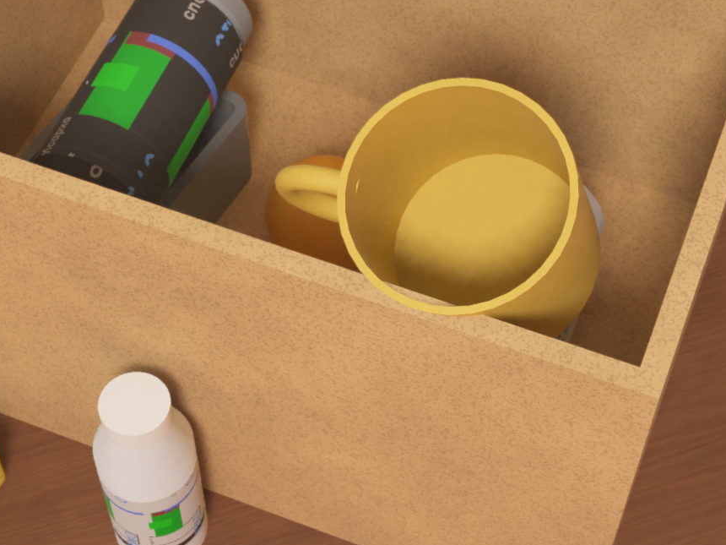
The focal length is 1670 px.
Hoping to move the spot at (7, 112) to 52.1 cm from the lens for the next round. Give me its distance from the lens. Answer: 88.4 cm, roughly.
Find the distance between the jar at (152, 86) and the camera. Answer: It's 79.1 cm away.
